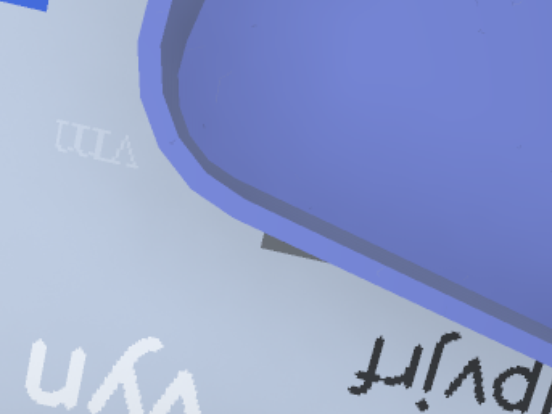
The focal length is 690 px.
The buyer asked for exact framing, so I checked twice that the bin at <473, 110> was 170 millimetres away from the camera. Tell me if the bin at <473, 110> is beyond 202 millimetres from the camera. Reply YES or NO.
NO
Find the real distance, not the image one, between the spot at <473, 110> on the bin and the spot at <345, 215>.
39 millimetres
